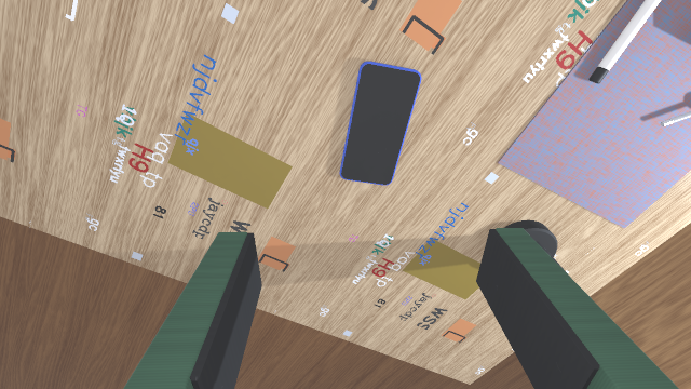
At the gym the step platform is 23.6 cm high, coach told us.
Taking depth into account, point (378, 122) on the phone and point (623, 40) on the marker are 26.1 cm apart.
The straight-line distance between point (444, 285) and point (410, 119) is 28.6 cm.
